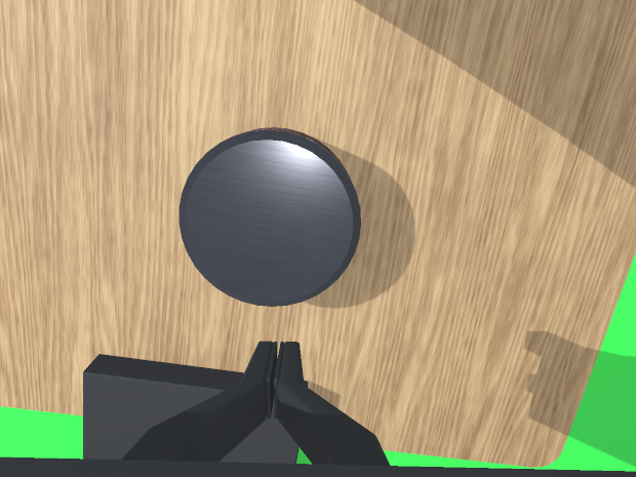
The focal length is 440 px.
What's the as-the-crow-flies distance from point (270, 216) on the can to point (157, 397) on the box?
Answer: about 12.7 centimeters
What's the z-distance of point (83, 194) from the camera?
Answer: about 23.2 centimeters
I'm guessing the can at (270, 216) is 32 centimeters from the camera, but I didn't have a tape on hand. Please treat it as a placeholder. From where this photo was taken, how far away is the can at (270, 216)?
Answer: about 20 centimeters
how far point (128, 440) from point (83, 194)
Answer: about 14.2 centimeters
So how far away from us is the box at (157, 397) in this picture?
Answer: about 24.5 centimeters
